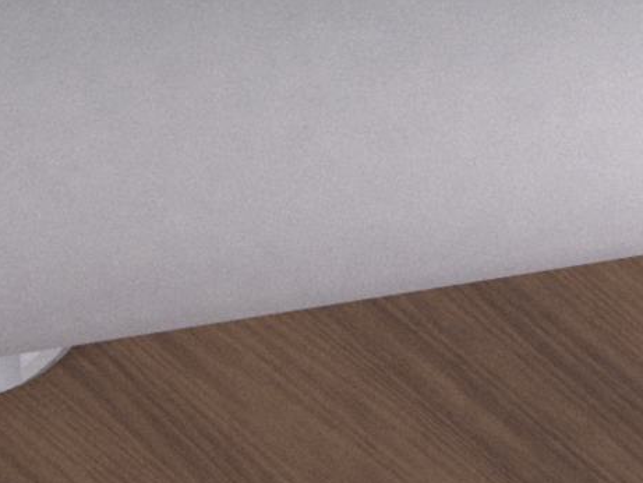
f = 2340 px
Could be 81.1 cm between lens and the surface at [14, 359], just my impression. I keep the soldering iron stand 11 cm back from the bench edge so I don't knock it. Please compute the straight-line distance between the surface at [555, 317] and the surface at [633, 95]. 46.1 cm.
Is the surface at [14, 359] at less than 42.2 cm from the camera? No.
